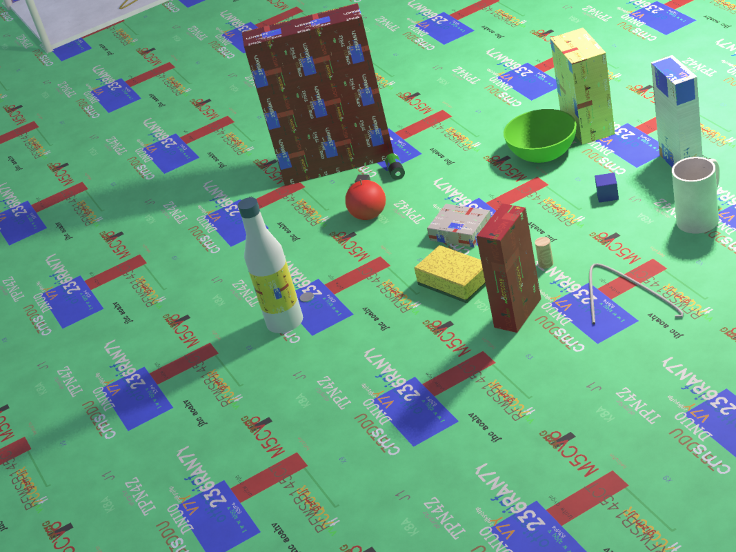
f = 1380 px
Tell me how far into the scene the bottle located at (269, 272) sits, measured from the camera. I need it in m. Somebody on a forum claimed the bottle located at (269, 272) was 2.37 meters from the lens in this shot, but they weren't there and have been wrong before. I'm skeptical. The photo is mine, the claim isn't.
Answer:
about 2.1 meters
